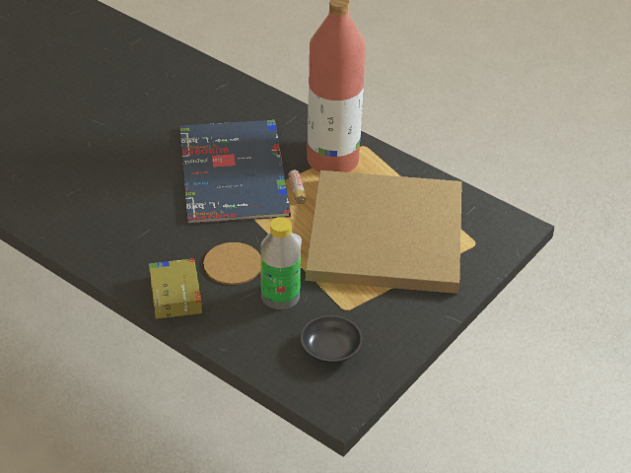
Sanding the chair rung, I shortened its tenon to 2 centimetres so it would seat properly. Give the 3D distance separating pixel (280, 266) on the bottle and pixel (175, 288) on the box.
Straight-line distance, pixel (280, 266) on the bottle to pixel (175, 288) on the box: 17 centimetres.
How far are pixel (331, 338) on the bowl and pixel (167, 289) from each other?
In the real scene, pixel (331, 338) on the bowl and pixel (167, 289) are separated by 26 centimetres, point to point.
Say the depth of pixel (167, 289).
Along the camera's viewing axis, pixel (167, 289) is 193 centimetres out.
